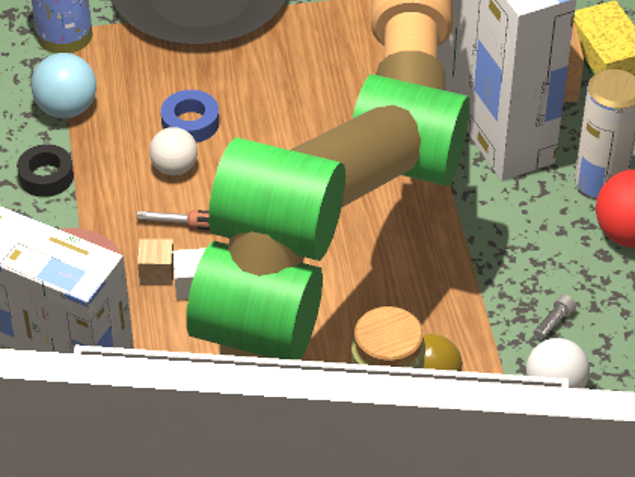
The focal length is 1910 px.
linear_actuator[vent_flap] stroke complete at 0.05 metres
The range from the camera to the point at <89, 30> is 2.04 metres.
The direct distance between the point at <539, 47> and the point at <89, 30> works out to 0.52 metres.
